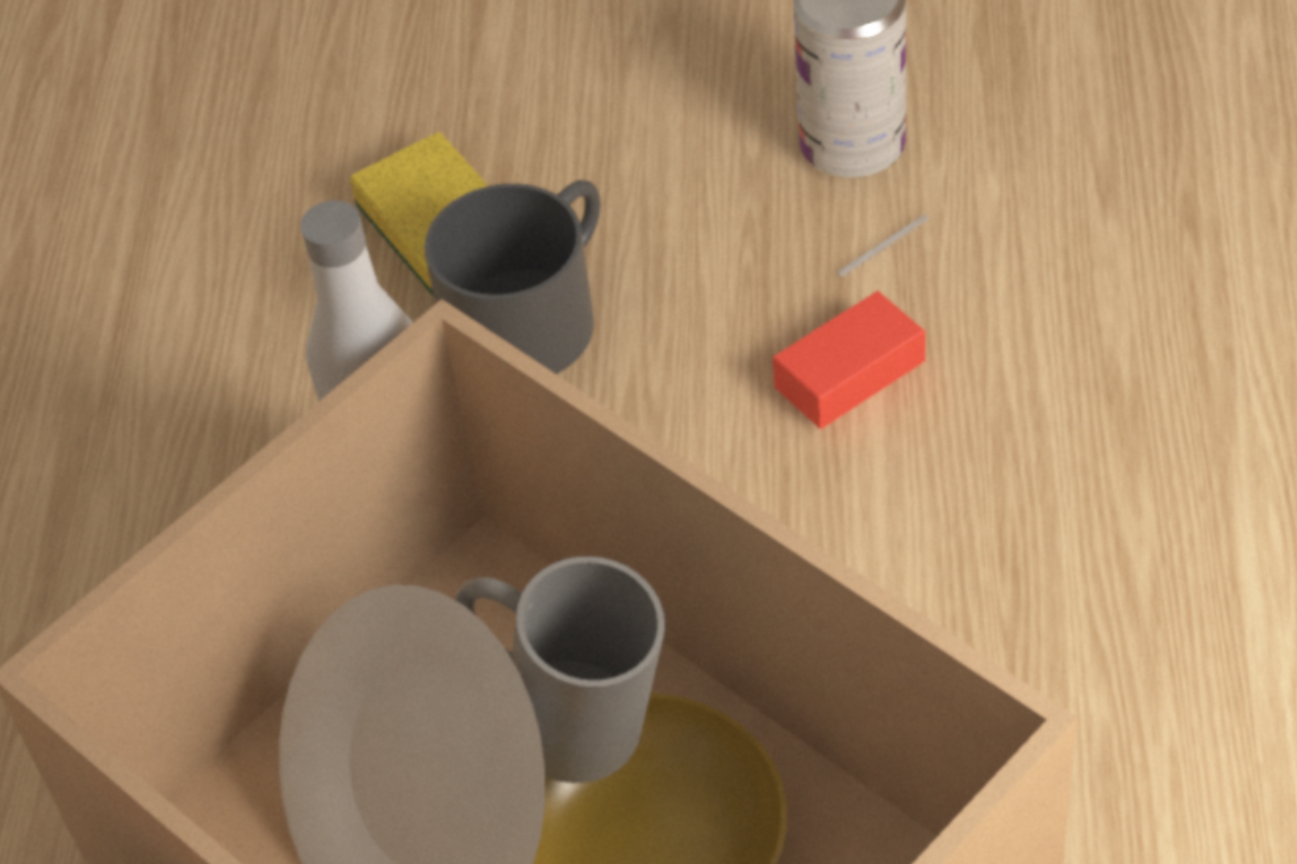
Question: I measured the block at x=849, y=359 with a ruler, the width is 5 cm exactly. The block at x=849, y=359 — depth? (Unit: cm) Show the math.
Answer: Real size = 5.0 cm (your figure)
Endpoints: (826, 322), (872, 394)
Size in the image = sqrt((872 - 826)^2 + (394 - 322)^2) = 85 px
Focal length: about 2550 px
Depth = focal length * real size / size in the image = 2550 * 5.0 / 85 = 150.0 cm
